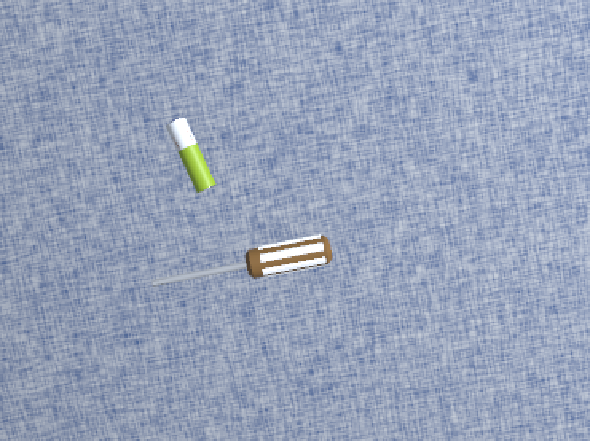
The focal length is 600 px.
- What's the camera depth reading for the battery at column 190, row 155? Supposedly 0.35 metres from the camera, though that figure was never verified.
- 0.398 metres
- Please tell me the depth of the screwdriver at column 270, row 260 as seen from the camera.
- 0.4 metres
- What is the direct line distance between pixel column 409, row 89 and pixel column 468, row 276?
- 0.136 metres
